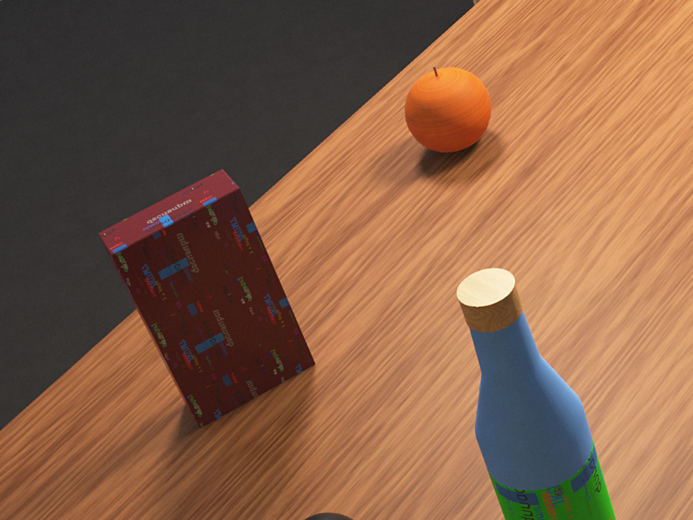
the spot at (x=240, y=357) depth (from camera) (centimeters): 102
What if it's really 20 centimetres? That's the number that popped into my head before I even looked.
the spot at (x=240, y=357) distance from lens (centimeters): 102
